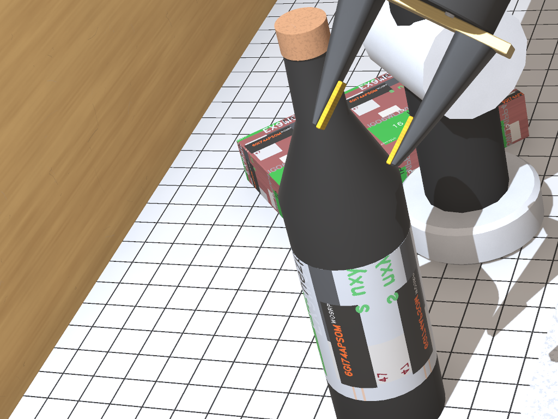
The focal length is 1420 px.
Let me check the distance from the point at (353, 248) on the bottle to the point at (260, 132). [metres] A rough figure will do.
0.37 m
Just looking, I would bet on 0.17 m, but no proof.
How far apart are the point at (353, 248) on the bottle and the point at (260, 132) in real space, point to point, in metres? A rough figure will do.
0.37 m
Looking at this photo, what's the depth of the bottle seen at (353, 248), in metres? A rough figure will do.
0.84 m
